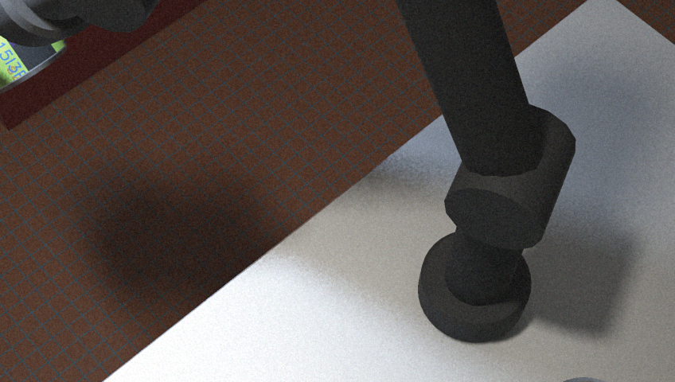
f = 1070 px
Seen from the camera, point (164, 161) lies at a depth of 1814 millimeters.
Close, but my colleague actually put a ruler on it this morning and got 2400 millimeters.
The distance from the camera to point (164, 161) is 2400 millimeters.
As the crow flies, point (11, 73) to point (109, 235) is 1221 millimeters.
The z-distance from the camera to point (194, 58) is 2544 millimeters.
